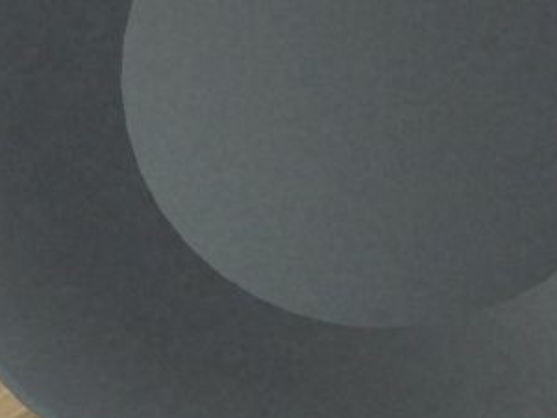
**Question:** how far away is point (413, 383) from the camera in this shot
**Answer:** About 21.8 centimetres.

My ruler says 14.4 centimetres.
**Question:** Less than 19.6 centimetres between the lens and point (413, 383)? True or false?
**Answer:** True

